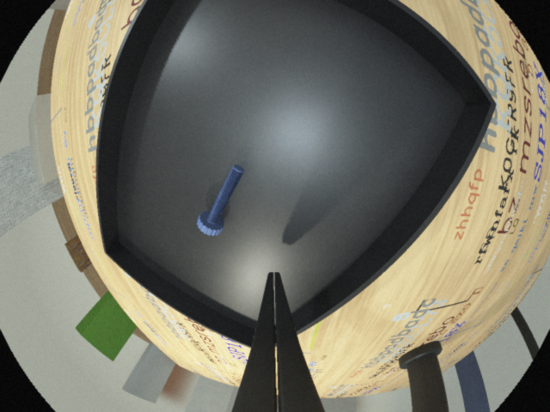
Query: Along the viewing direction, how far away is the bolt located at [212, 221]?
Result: The camera is 12.2 centimeters from the bolt located at [212, 221].
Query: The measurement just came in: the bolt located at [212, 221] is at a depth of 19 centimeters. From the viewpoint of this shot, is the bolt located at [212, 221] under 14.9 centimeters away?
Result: no
